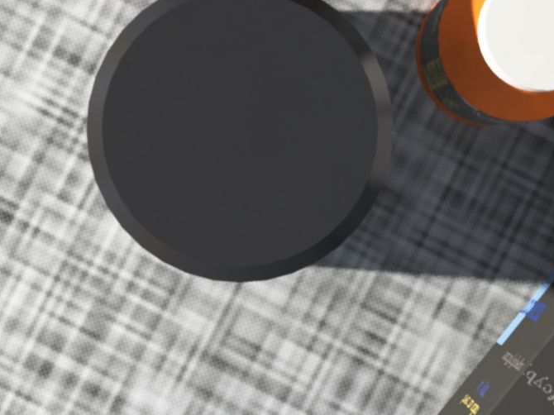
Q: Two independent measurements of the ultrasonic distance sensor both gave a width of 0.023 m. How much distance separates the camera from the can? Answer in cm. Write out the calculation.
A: Actual size ≈ 7.3 cm
Edges: (132, 20), (348, 237)
Size in the image = sqrt((348 - 132)^2 + (237 - 20)^2) = 306 px
Focal length ≈ 1890 px
Depth = focal length * actual size / size in the image = 1890 * 7.3 / 306 = 45.1 cm
